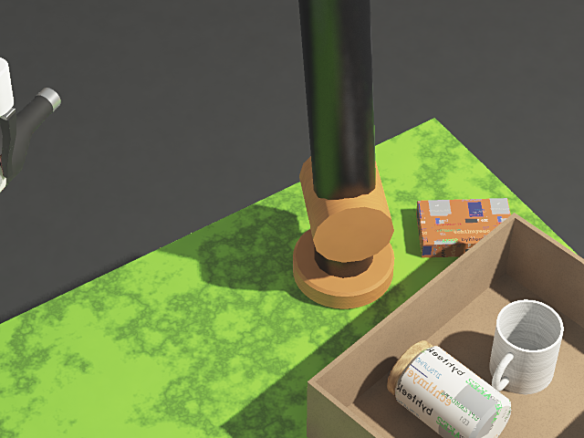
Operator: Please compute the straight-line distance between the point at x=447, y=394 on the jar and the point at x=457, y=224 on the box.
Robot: About 35 cm.
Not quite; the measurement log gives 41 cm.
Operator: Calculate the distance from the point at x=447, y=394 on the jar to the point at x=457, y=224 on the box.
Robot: 41 cm.
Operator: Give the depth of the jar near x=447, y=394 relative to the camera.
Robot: About 213 cm.
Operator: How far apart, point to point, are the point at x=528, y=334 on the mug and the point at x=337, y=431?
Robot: About 38 cm.
